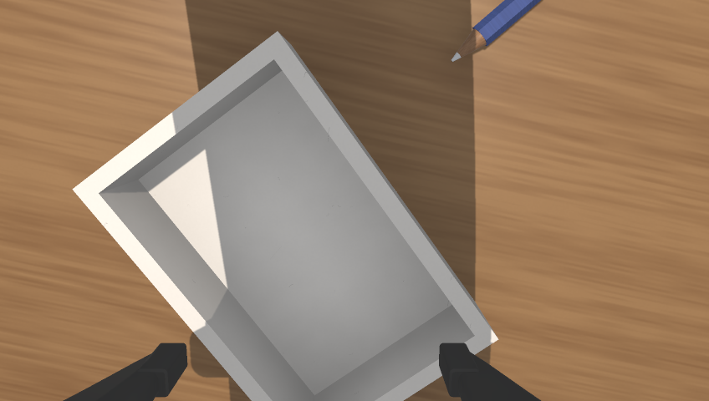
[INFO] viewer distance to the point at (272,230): 19 centimeters
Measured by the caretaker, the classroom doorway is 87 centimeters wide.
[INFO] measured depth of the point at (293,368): 20 centimeters
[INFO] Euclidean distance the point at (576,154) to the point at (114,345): 20 centimeters
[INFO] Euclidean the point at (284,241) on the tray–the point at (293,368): 6 centimeters
